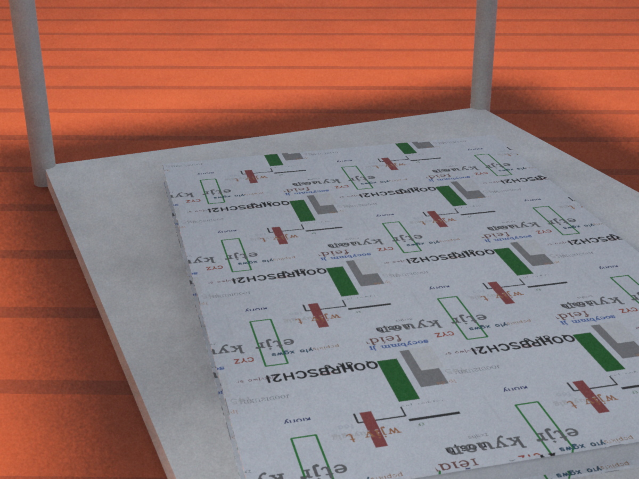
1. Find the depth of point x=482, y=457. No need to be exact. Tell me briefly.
The distance between the lens and point x=482, y=457 is 26 cm.
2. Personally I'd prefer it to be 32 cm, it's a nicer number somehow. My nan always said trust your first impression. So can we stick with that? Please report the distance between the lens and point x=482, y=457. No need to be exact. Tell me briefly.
The camera sees point x=482, y=457 at a depth of 26 cm.
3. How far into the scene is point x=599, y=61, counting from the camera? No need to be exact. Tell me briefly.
Point x=599, y=61 is at a depth of 69 cm.
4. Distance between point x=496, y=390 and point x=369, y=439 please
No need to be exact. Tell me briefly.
In the real scene, point x=496, y=390 and point x=369, y=439 are separated by 4 cm, point to point.
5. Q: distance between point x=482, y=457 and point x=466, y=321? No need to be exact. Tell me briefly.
The Euclidean distance from point x=482, y=457 to point x=466, y=321 measures 7 cm.
